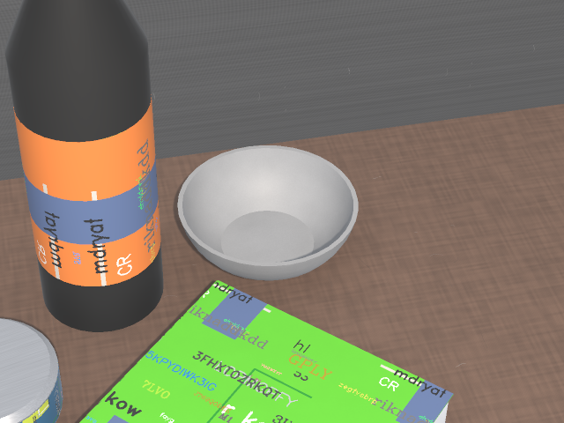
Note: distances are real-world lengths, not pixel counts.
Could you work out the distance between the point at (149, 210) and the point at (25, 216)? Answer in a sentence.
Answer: The vector from the point at (149, 210) to the point at (25, 216) has a length of 14.9 cm.
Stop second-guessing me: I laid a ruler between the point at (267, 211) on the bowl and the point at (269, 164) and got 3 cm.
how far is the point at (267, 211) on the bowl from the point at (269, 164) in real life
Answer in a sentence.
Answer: The point at (267, 211) on the bowl and the point at (269, 164) are 3 cm apart.
